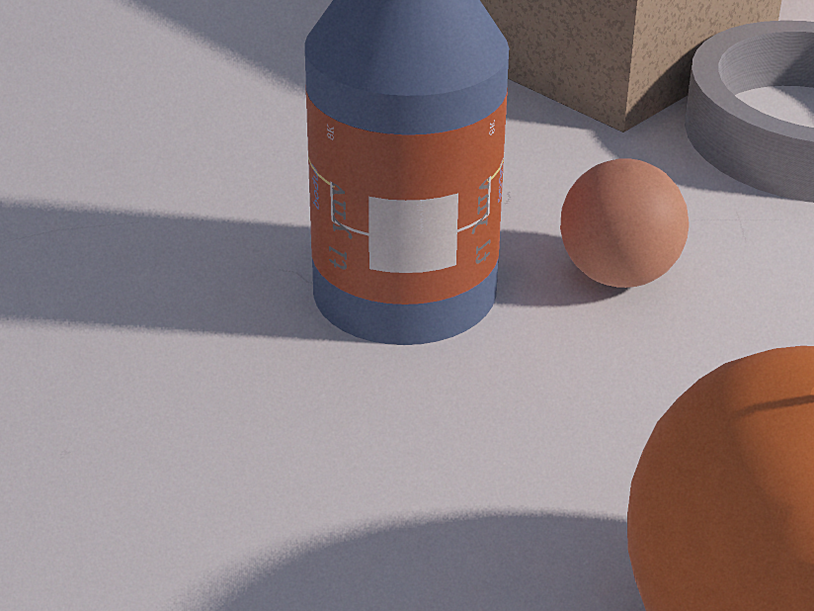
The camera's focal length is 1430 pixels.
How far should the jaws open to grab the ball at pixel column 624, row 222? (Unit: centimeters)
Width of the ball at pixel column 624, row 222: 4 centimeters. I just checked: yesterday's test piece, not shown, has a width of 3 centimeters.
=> 4 centimeters
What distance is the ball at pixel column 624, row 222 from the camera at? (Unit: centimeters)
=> ~44 centimeters
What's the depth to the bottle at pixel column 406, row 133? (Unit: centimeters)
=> ~39 centimeters
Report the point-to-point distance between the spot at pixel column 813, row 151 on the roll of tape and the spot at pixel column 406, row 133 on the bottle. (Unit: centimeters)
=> ~17 centimeters
